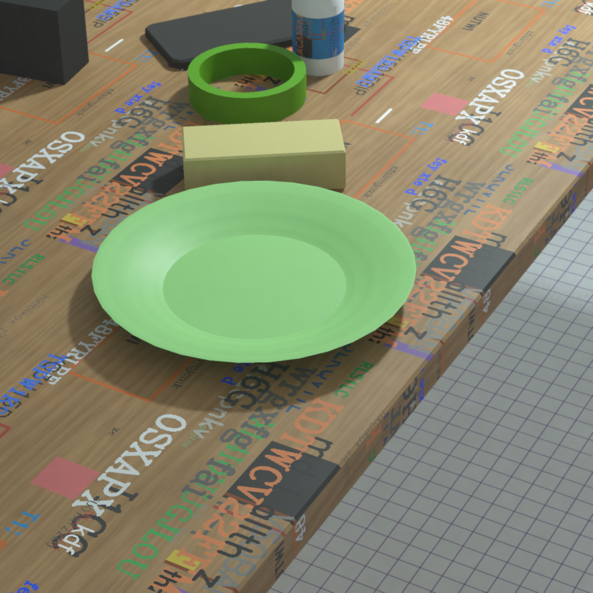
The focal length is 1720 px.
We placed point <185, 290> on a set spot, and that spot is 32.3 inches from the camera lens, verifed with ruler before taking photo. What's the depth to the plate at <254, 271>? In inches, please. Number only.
32.8
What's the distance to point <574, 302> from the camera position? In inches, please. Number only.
71.4
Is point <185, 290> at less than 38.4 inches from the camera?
Yes.
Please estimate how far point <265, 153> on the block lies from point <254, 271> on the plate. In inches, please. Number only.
3.2
